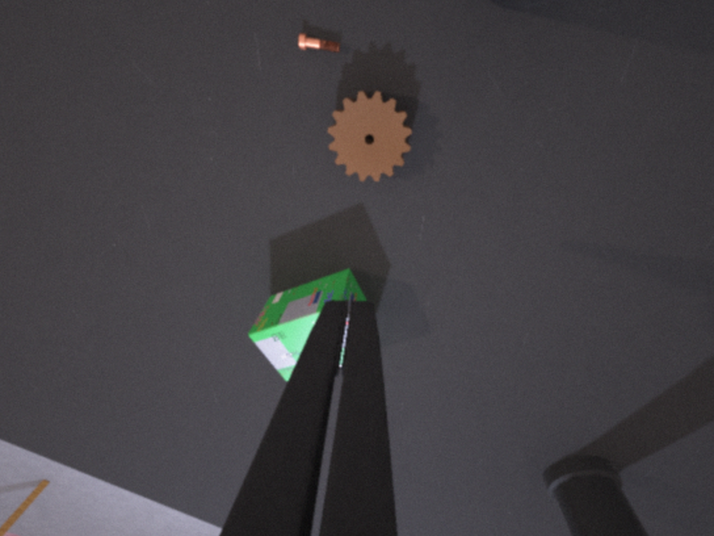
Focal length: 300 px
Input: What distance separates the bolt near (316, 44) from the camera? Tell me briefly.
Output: Roughly 17.6 centimetres from the viewpoint.
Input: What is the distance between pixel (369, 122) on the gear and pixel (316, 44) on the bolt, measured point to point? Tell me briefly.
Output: About 5.3 centimetres.
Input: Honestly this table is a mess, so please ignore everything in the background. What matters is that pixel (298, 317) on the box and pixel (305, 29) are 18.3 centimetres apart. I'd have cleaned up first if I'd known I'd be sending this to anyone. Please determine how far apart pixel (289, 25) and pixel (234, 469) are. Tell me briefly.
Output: 53.3 centimetres
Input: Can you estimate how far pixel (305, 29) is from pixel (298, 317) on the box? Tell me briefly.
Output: 18.3 centimetres
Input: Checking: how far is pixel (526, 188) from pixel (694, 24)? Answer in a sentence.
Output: I get 11.5 centimetres.
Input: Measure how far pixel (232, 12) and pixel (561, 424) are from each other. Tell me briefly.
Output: 48.3 centimetres
